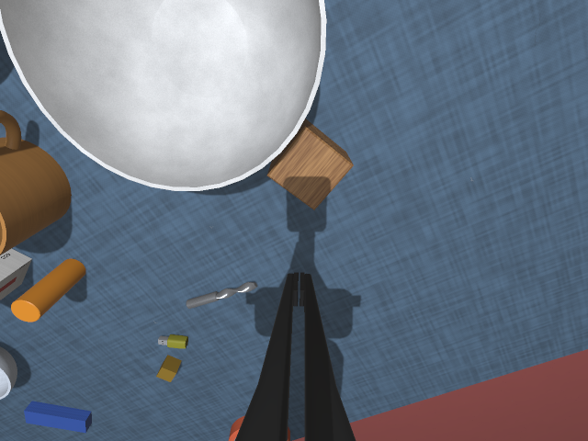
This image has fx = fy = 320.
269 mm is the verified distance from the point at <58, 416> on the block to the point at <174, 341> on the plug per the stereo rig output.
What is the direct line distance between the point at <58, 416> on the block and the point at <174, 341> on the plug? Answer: 269 mm.
